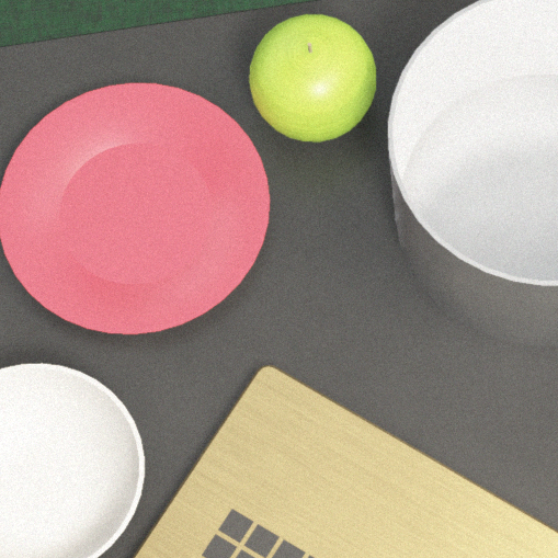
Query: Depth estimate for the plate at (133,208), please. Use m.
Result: roughly 1.56 m
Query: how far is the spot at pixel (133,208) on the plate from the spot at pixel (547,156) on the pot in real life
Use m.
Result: roughly 0.27 m
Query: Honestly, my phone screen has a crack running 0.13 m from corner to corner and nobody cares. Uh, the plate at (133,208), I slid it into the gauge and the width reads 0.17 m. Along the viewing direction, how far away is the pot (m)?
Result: roughly 1.53 m
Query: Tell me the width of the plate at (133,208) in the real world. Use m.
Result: 0.17 m
